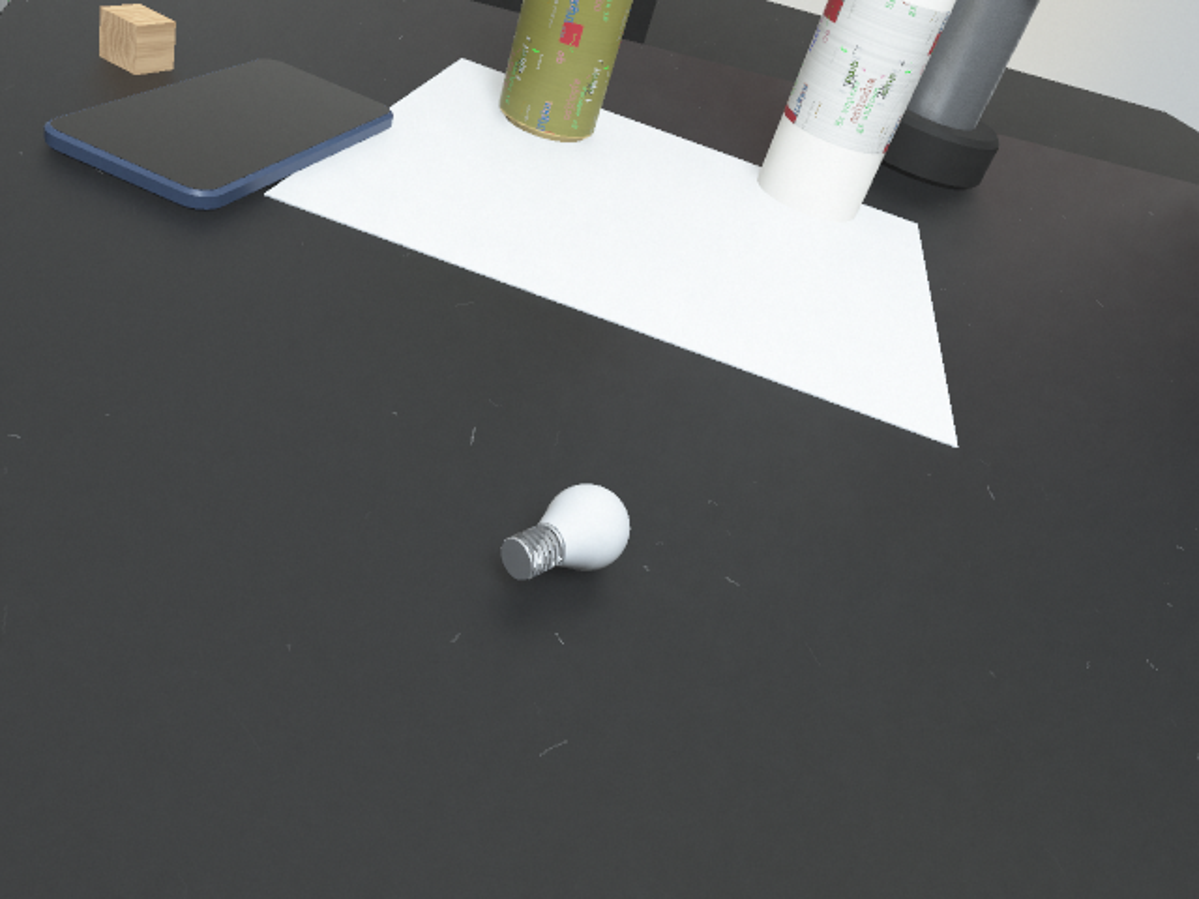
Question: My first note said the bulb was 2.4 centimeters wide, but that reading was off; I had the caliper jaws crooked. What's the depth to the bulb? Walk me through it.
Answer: Physical size ≈ 1.9 cm
Endpoints: (559, 495), (569, 565)
Size in pixels = sqrt((569 - 559)^2 + (565 - 495)^2) = 71 px
Focal length ≈ 1040 px
Depth = focal length * physical size / size in pixels = 1040 * 1.9 / 71 = 27.8 cm
